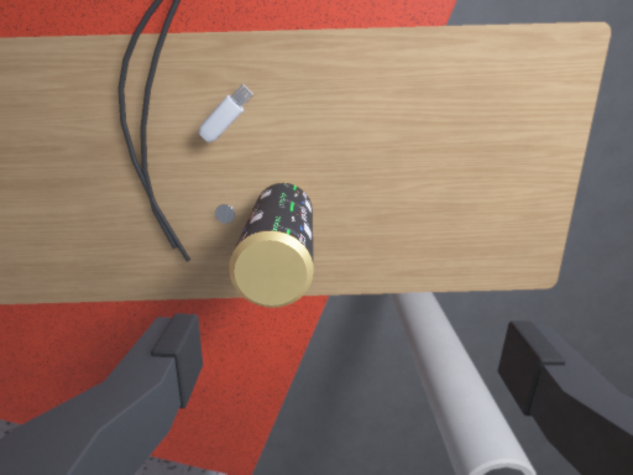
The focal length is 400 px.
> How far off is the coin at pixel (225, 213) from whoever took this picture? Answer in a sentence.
I'd estimate 37.1 centimeters.
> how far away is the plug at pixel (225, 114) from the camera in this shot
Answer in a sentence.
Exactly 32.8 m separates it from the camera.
It looks closer to 32.8 centimeters, so I'd double-check that 32.8 m.
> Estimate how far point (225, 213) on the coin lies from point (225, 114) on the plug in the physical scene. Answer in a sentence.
That's roughly 9 centimeters.
